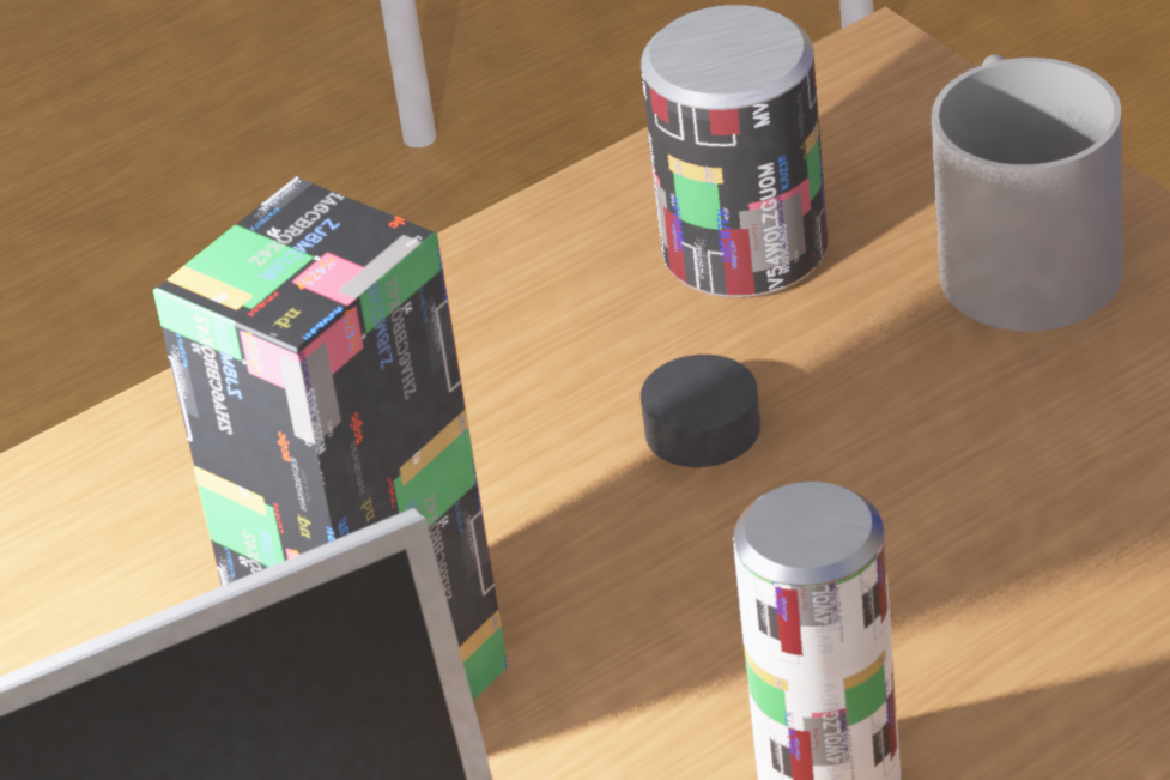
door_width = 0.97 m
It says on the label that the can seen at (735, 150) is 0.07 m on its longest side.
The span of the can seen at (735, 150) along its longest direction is 0.07 m.
